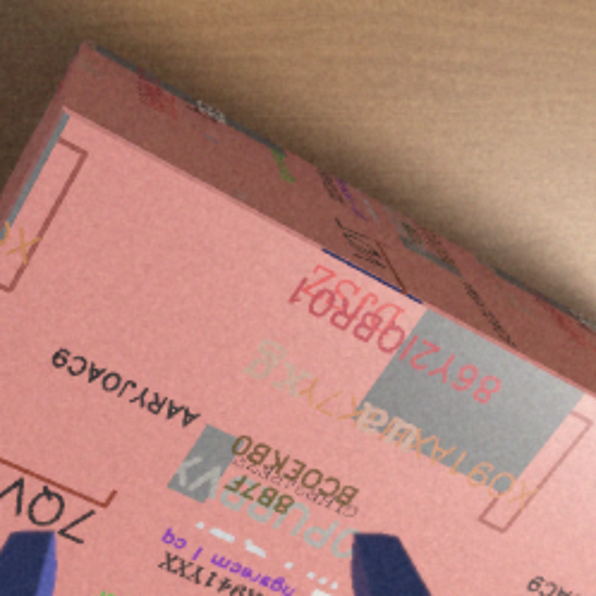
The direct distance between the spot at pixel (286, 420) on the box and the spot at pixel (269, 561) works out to 0.04 metres.
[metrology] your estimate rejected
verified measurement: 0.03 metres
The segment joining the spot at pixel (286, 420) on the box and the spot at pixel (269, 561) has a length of 0.03 metres.
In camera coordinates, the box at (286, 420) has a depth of 0.18 metres.
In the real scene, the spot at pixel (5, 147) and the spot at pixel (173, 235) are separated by 0.07 metres, point to point.
